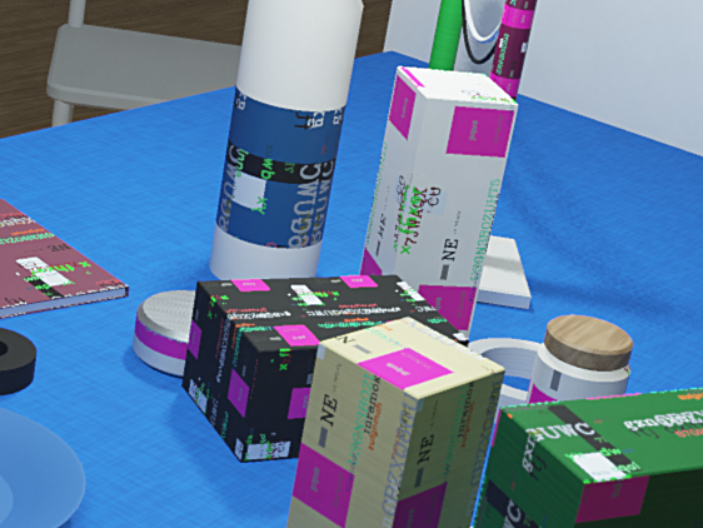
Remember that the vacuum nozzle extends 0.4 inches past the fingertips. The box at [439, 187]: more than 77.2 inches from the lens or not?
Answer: No.
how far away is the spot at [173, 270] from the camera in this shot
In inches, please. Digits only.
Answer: 54.5
